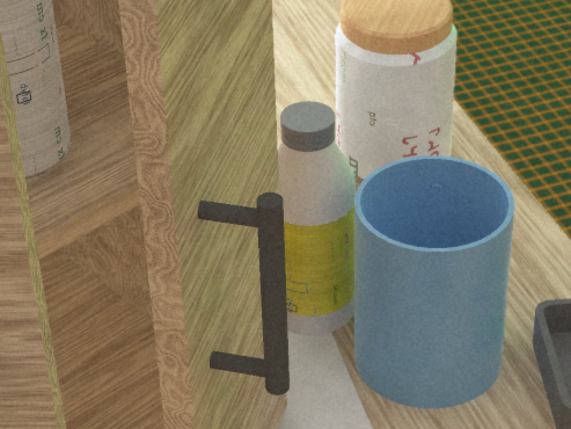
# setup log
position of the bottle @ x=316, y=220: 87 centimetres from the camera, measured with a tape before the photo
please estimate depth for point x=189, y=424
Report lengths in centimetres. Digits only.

68.7

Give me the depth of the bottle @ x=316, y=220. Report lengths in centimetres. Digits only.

87

